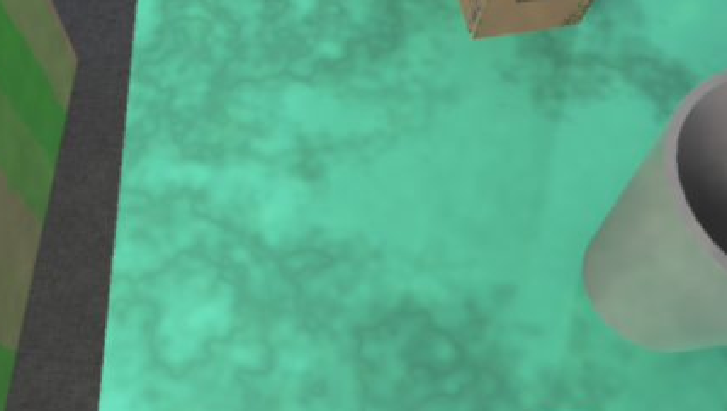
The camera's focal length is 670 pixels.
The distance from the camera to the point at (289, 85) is 27 centimeters.
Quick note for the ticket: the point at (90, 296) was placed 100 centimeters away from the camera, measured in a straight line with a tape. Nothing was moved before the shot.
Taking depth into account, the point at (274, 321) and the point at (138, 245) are 6 centimeters apart.
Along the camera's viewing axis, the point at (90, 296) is 100 centimeters out.
